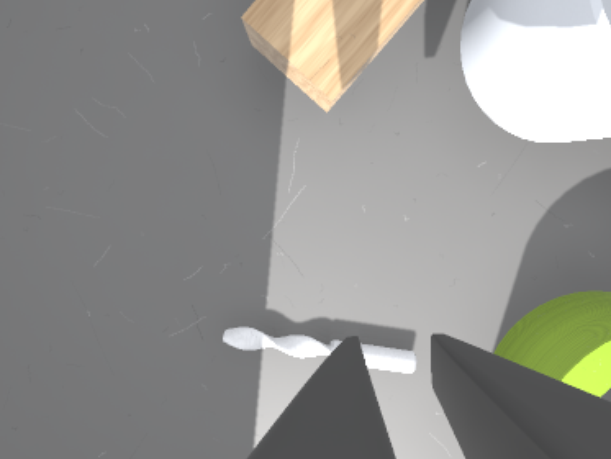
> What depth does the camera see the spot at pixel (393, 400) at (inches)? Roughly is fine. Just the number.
9
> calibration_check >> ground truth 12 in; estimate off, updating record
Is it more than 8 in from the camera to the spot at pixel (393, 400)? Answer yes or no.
yes
